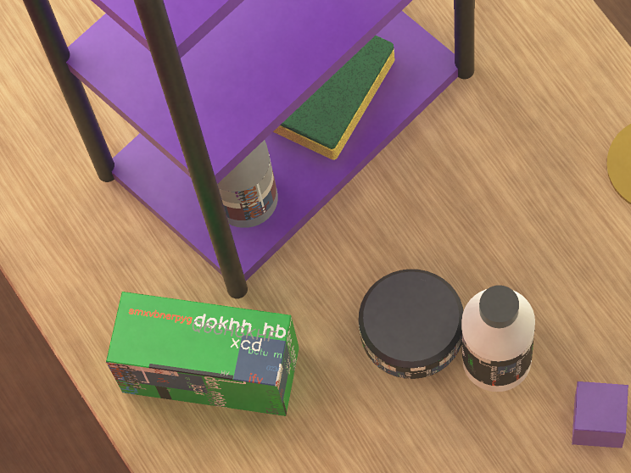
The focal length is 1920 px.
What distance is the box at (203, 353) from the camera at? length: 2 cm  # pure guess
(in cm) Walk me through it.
Real size: about 14.5 cm
Opposite edges: (111, 340), (295, 366)
Apparent size = sqrt((295 - 111)^2 + (366 - 340)^2) = 186 px
Depth = focal length * real size / apparent size = 1920 * 14.5 / 186 = 149.7 cm
